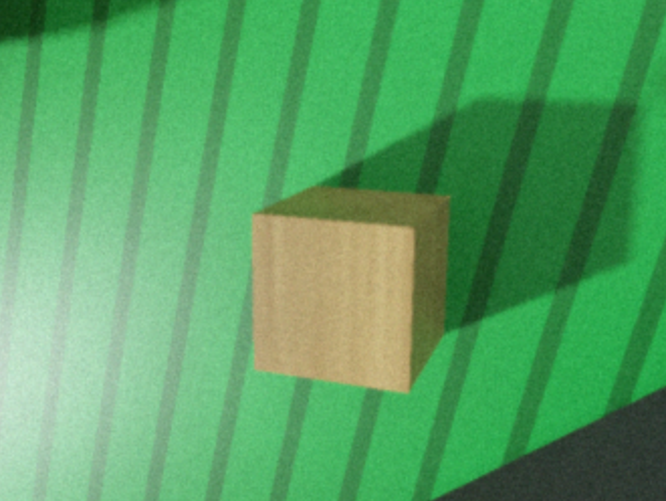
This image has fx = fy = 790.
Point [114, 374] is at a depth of 17.2 centimeters.
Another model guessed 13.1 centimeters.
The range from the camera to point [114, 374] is 17.2 centimeters.
